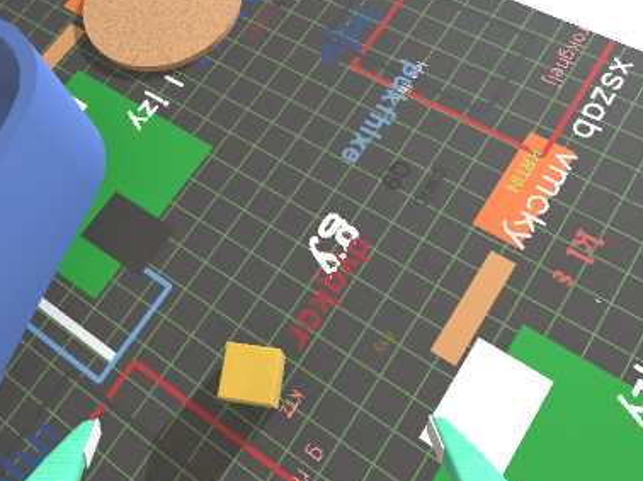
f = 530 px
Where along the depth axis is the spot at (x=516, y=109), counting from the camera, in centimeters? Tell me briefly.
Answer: It's 27 centimetres away.
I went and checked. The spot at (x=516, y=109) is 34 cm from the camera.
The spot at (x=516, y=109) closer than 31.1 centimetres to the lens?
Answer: No.
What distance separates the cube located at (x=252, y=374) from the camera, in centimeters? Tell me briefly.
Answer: The depth is 25.9 centimetres.
